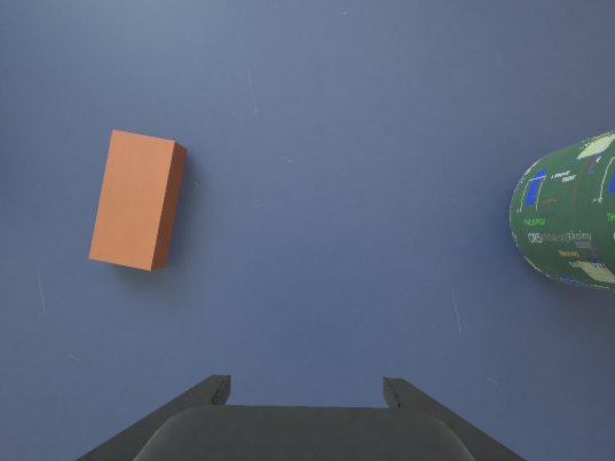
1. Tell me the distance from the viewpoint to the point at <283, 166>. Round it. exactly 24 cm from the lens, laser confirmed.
The answer is 24 cm.
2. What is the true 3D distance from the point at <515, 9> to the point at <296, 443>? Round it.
Straight line: 28 cm.
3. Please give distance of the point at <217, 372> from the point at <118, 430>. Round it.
I get 8 cm.
